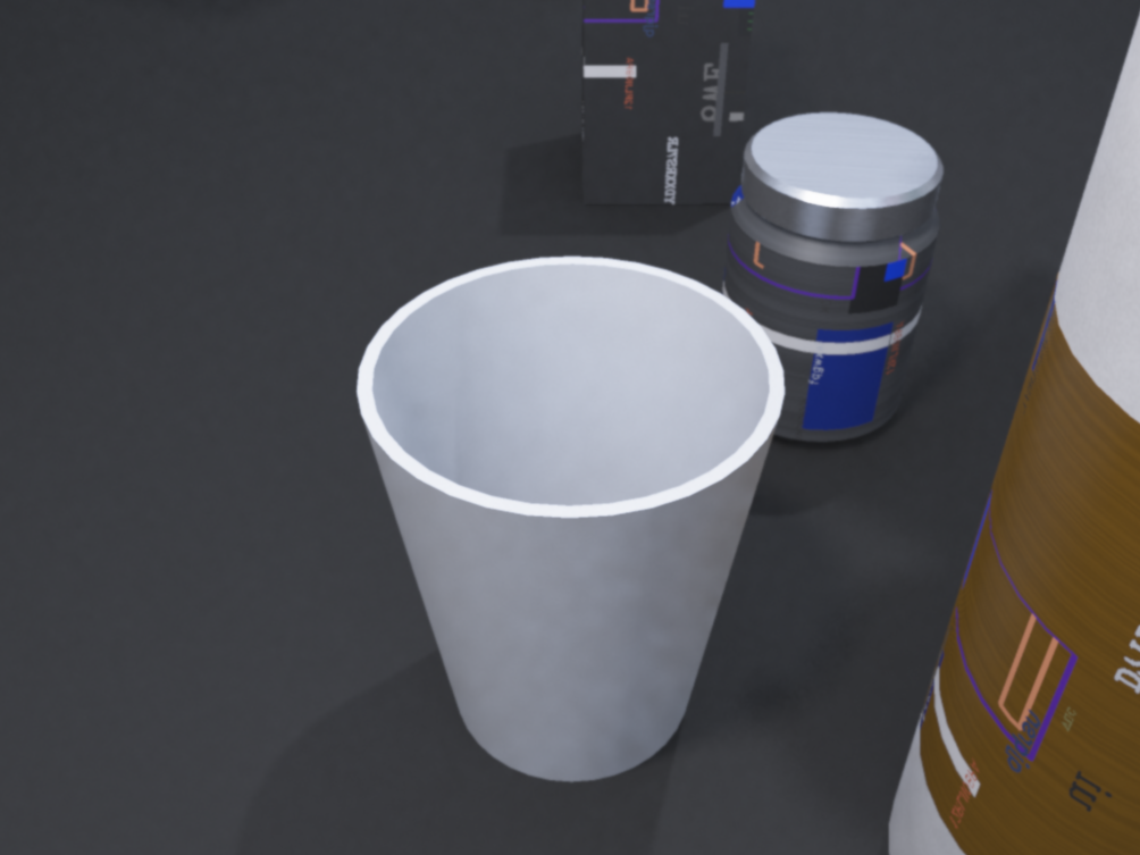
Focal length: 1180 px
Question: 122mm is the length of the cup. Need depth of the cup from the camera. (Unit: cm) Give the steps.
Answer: Actual size = 12.2 cm (from the question)
Edge pixels: (528, 260), (680, 720)
Apparent size = sqrt((680 - 528)**2 + (720 - 260)**2) = 484 px
Depth = focal length * actual size / apparent size = 1180 * 12.2 / 484 = 29.7 cm
